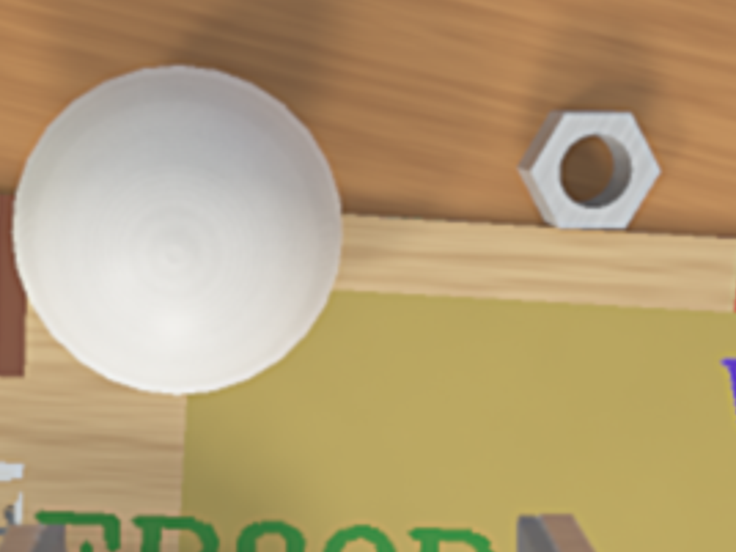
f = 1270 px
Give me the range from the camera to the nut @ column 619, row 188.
29.8 cm
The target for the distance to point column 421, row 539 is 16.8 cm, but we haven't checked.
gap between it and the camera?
31.2 cm
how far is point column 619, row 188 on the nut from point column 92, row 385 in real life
13.1 cm
